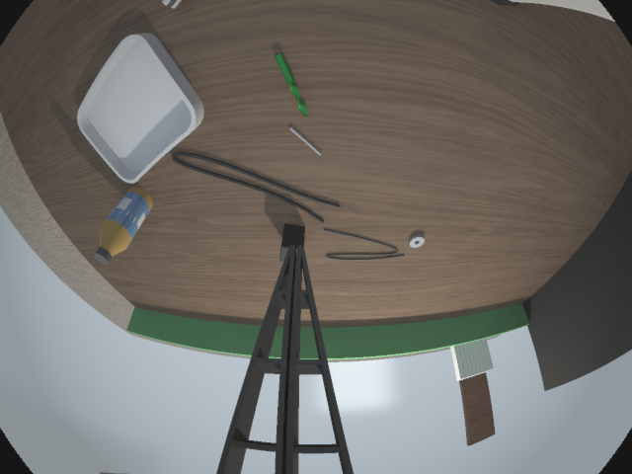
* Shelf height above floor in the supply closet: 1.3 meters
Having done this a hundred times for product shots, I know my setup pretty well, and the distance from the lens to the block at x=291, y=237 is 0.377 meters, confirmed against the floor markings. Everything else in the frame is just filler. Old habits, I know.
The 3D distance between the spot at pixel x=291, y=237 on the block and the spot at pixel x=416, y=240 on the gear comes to 0.237 meters.
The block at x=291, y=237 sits 0.377 meters from the camera.
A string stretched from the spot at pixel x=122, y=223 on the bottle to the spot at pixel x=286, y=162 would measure 0.283 meters.
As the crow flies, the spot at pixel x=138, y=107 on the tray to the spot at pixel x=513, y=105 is 0.542 meters.
